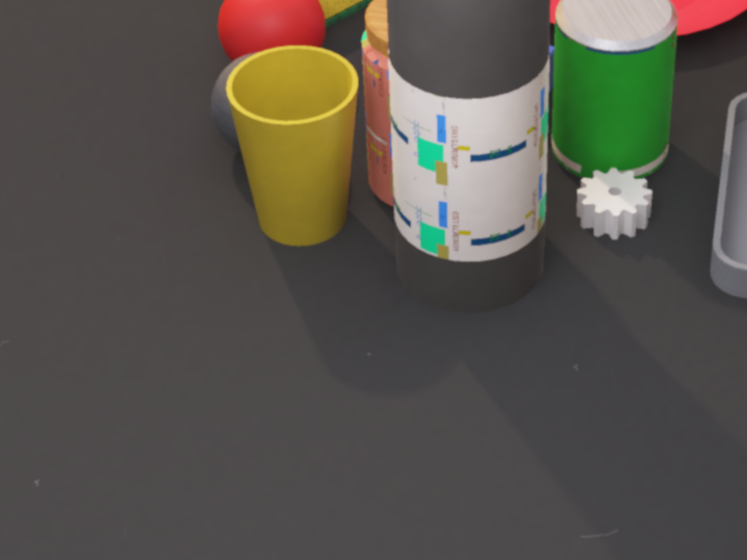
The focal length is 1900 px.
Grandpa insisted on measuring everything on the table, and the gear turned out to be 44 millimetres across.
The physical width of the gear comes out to 44 millimetres.
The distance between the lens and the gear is 1151 millimetres.
